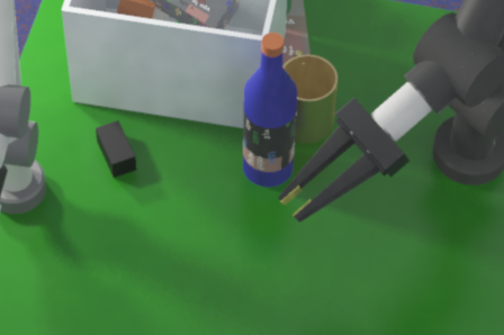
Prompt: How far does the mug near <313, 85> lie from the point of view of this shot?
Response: approximately 2.56 metres

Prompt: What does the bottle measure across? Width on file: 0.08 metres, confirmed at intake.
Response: 0.08 metres

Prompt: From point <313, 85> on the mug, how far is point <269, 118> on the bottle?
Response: approximately 0.24 metres

